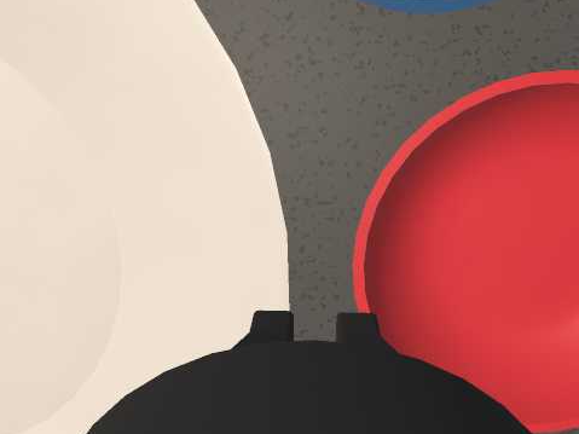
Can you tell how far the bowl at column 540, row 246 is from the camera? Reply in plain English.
The bowl at column 540, row 246 has a depth from the camera of 16.8 cm.
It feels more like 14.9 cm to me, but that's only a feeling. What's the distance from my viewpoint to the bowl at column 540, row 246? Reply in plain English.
The distance from the camera to the bowl at column 540, row 246 is 16.8 cm.
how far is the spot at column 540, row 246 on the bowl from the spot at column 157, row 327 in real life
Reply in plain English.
Between the spot at column 540, row 246 on the bowl and the spot at column 157, row 327, the distance is 11.7 cm.
